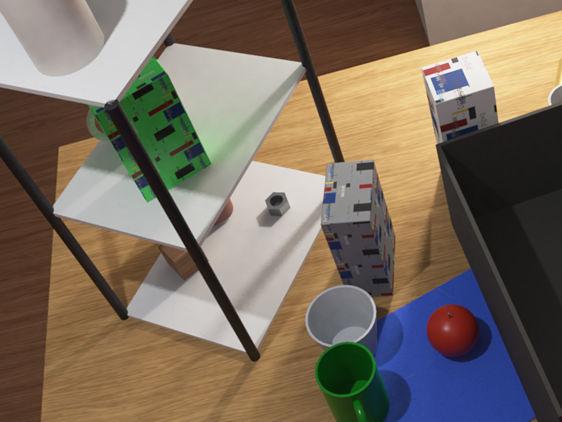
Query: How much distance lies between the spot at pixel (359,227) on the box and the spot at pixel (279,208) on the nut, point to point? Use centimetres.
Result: 25.4 cm
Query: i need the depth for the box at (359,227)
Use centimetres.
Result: 116.2 cm
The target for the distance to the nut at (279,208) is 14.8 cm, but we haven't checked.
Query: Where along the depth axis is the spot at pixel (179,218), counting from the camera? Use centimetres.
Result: 103.7 cm
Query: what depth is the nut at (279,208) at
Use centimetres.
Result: 139.6 cm
